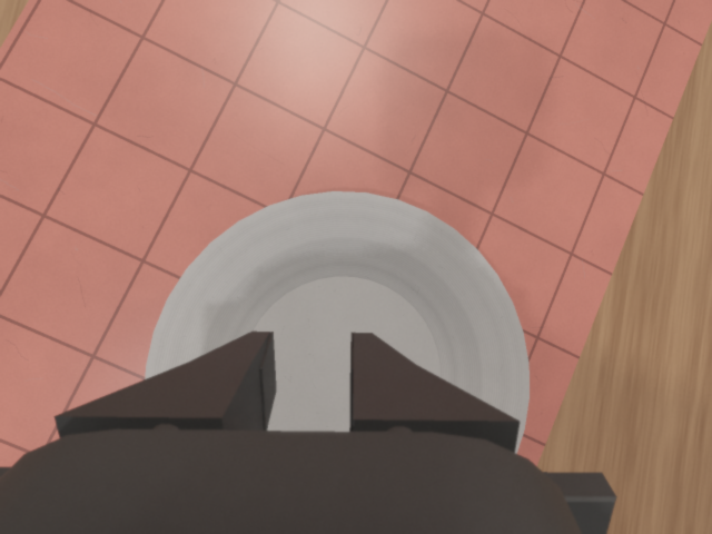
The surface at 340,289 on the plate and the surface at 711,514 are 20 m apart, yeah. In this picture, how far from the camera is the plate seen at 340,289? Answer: Around 20.6 centimetres.
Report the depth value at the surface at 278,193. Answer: Looks like 20.9 centimetres.
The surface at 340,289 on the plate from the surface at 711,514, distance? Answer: That 20 m doesn't fit this picture. I'd estimate 19.9 centimetres.
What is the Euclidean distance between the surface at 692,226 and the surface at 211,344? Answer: Roughly 22.4 centimetres in a straight line.
